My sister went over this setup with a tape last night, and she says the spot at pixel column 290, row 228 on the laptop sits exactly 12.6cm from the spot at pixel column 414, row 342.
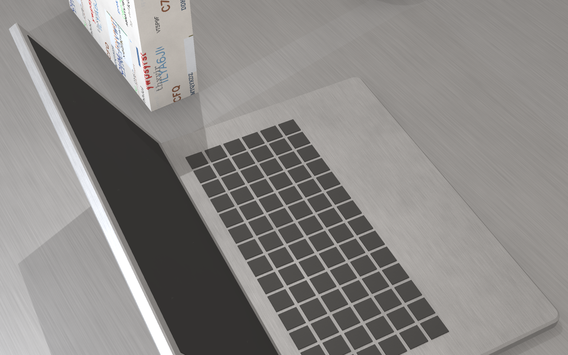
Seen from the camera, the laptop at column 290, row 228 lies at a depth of 63.2cm.
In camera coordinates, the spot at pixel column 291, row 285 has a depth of 60cm.
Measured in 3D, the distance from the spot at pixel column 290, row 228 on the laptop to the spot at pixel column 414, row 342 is 12.6cm.
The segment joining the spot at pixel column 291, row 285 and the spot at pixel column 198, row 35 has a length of 30.1cm.
